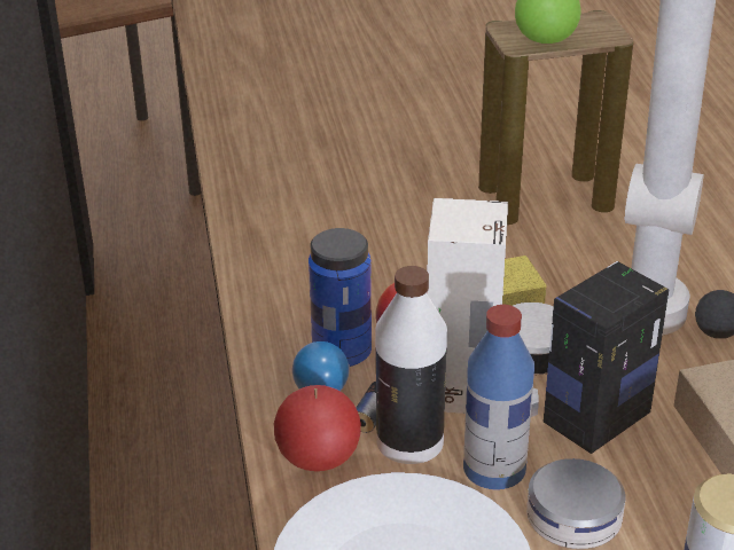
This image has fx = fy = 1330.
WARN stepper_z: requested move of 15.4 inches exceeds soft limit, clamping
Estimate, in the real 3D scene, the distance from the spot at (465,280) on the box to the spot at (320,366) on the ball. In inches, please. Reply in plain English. From the spot at (465,280) on the box to the spot at (320,366) on the ball it is 7 inches.
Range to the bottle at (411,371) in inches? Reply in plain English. The depth of the bottle at (411,371) is 46.5 inches.
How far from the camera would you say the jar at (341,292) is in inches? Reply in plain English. Seen from the camera, the jar at (341,292) lies at a depth of 51.2 inches.
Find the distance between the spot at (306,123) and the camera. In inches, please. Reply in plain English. The spot at (306,123) has a depth from the camera of 70.2 inches.
